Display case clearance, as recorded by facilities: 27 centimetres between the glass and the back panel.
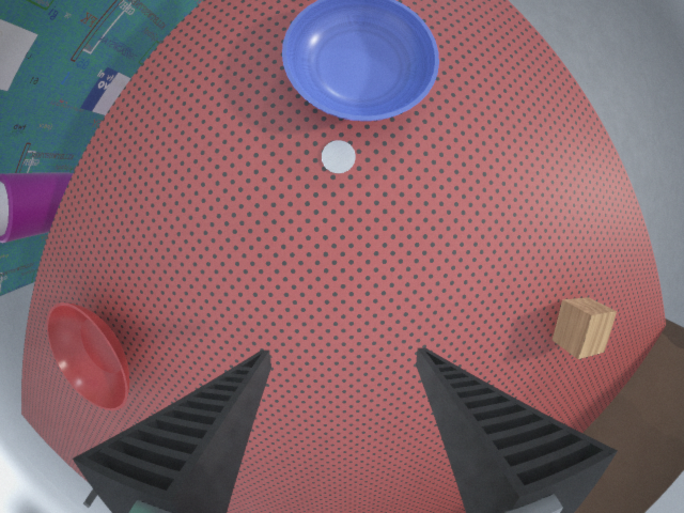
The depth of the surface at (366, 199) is 21 centimetres.
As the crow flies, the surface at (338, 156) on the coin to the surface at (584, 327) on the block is 27 centimetres.
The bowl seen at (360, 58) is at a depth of 18 centimetres.
